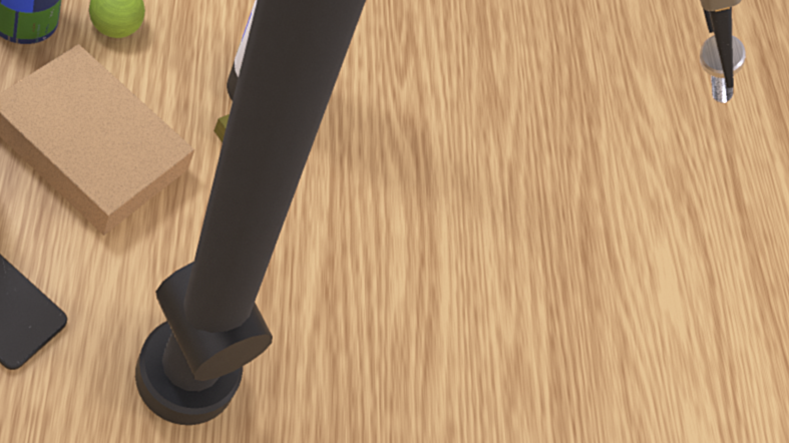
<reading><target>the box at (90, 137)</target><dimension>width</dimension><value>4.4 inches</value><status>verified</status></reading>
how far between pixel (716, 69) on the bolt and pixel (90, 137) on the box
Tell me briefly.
Straight line: 20.5 inches.
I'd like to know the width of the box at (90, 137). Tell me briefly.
4.4 inches
